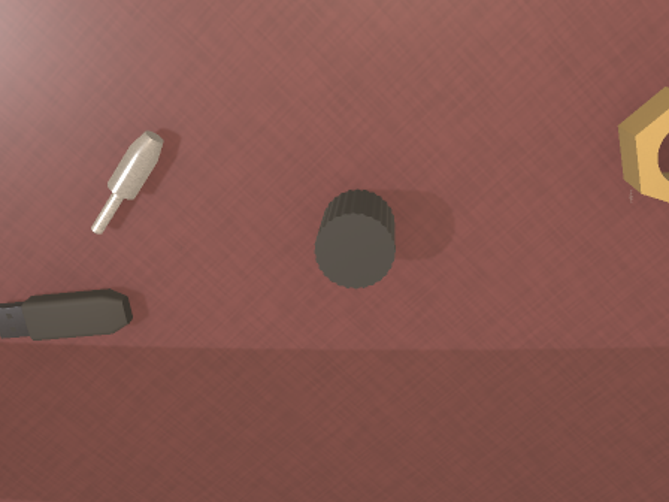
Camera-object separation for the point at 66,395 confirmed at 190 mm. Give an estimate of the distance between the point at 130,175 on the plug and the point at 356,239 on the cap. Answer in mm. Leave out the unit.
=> 55
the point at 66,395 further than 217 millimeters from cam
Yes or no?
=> No.
